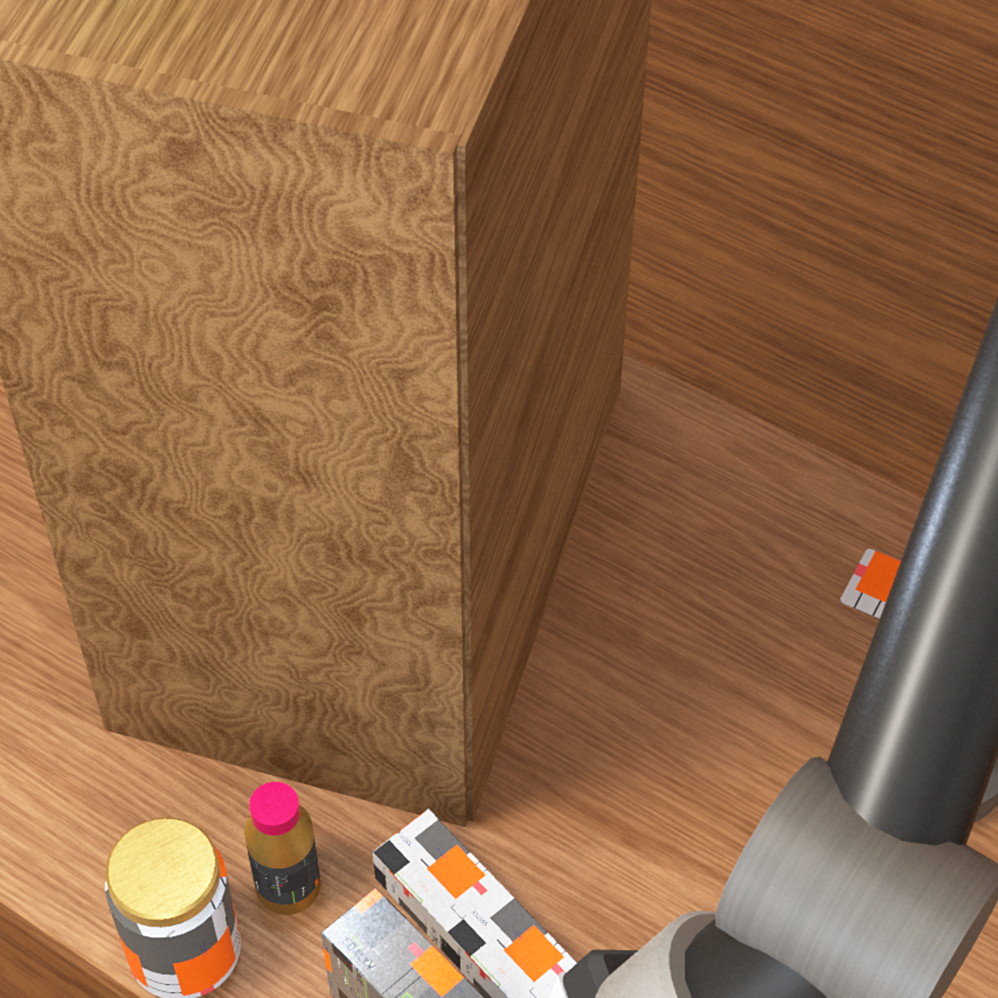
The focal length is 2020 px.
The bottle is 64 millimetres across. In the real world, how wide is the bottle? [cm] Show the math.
Real span = 6.4 cm (from the question)
So the width is 6.4 cm.
